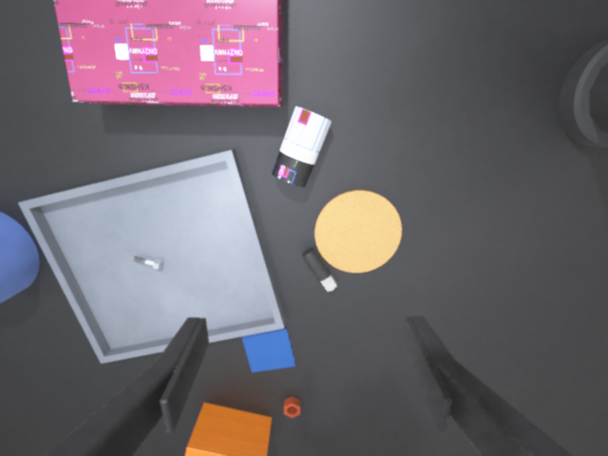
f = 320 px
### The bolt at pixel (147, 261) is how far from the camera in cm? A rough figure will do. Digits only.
33

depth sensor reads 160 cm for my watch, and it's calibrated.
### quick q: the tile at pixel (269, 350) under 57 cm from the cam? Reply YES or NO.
YES

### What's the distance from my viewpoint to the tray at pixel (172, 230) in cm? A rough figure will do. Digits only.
32

